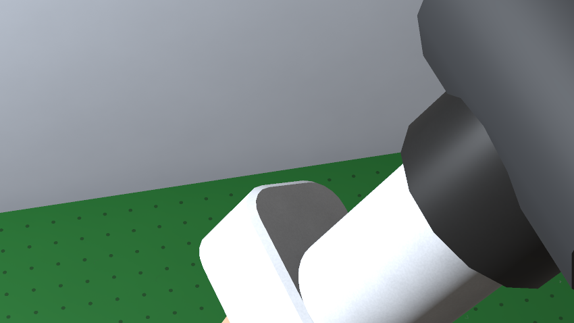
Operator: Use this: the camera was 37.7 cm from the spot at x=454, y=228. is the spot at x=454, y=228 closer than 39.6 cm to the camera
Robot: yes
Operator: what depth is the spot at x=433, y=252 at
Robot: 39.3 cm
